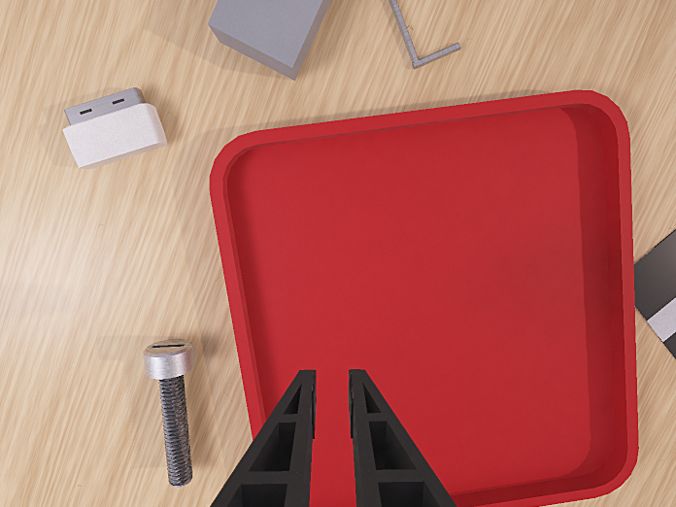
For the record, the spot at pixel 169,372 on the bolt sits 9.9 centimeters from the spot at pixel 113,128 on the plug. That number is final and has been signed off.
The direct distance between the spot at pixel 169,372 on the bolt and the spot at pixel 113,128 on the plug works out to 9.9 centimeters.
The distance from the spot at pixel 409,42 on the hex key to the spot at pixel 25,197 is 17.2 centimeters.
